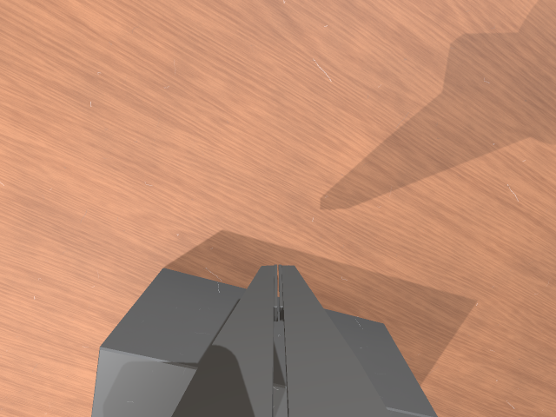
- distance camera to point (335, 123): 0.155 meters
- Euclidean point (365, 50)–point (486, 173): 0.119 meters
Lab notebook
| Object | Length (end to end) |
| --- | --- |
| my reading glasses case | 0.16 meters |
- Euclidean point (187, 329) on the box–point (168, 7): 0.184 meters
